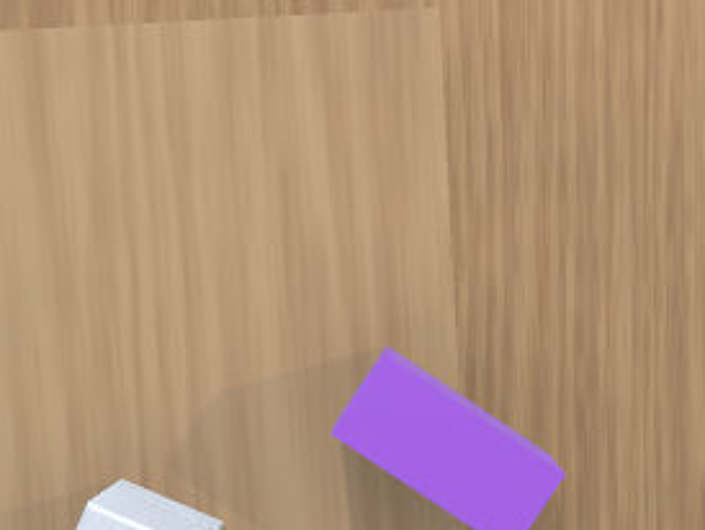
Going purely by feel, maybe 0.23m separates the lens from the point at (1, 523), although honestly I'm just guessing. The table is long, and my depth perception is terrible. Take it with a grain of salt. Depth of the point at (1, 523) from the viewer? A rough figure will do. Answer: 0.36m
